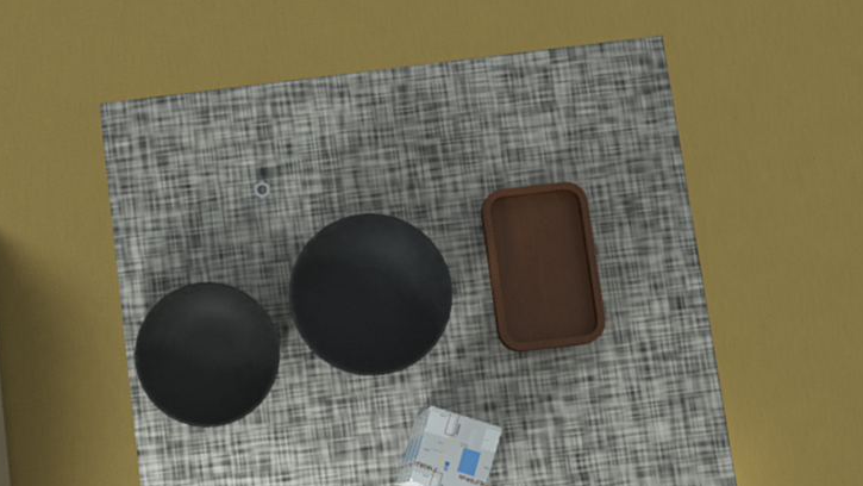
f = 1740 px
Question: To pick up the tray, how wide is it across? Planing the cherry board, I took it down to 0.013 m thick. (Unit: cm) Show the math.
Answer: Depth ~ 182.0 cm
Opposite edges: (490, 274), (596, 259)
Size in the image = sqrt((596 - 490)**2 + (274 - 259)**2) = 107 px
Physical size = depth * size in the image / focal length = 182.0 * 107 / 1740 = 11.2 cm
